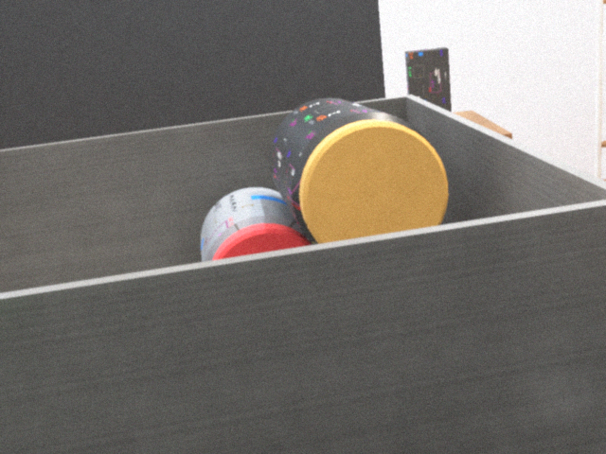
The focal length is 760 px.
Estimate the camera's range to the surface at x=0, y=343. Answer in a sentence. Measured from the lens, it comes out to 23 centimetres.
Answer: It's 23 centimetres, as stated.
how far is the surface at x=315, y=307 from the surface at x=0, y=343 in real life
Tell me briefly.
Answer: Straight line: 9.6 centimetres.
